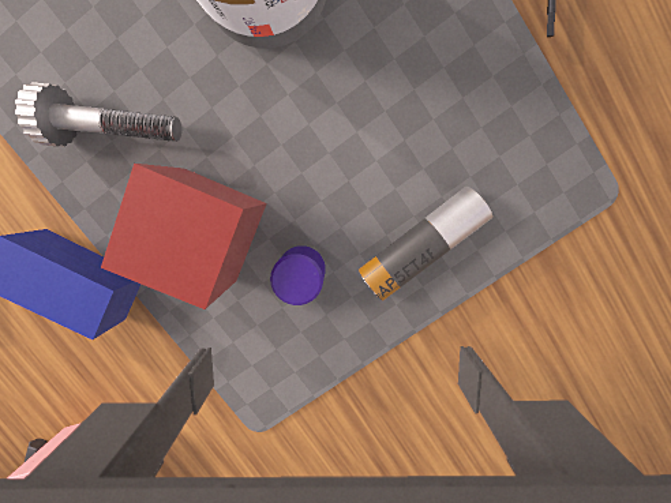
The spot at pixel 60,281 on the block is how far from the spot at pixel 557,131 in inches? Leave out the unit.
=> 10.3
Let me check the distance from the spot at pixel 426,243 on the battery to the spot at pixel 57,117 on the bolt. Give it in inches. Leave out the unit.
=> 7.3
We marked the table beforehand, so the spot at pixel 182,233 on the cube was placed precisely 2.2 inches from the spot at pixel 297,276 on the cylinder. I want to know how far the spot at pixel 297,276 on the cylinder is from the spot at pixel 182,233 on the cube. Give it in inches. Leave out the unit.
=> 2.2
